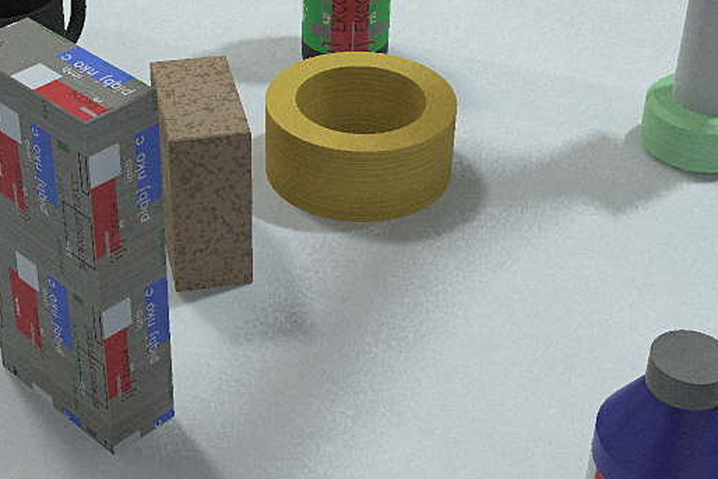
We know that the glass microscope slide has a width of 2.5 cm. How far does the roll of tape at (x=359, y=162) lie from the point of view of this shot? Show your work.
Physical size ≈ 10.7 cm
Opposite edges: (266, 136), (453, 136)
Apparent size = 453 − 266 = 187 px
Focal length ≈ 1440 px
Distance = focal length × physical size / apparent size = 1440 × 10.7 / 187 = 82.4 cm
